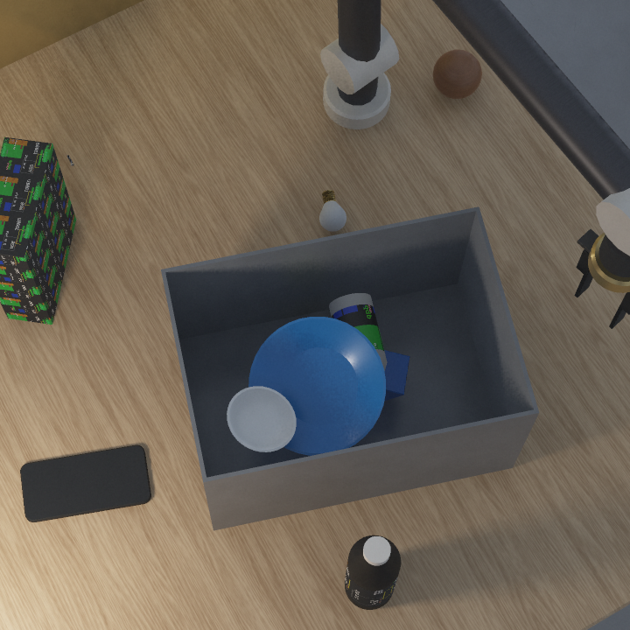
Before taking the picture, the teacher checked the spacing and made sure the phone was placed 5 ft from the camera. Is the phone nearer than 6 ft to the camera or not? yes
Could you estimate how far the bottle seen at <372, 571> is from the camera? roughly 4 ft
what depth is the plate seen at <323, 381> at roughly 5 ft
